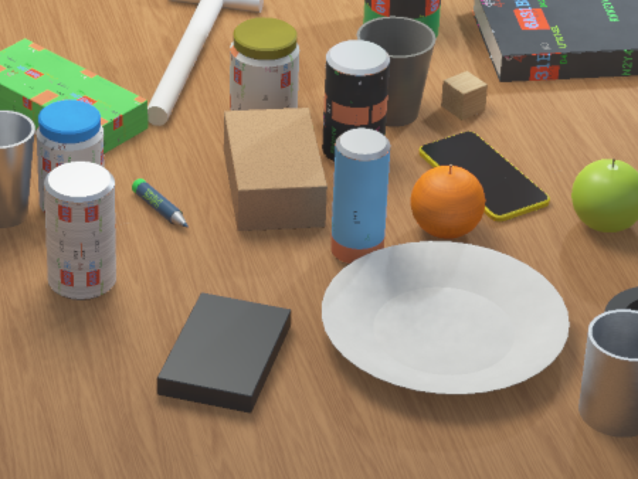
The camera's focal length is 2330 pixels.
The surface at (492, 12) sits 8.7 feet from the camera.
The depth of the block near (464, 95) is 8.2 feet.
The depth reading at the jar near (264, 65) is 8.1 feet.
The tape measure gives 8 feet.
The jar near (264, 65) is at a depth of 8 feet.
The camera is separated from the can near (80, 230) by 7.2 feet.
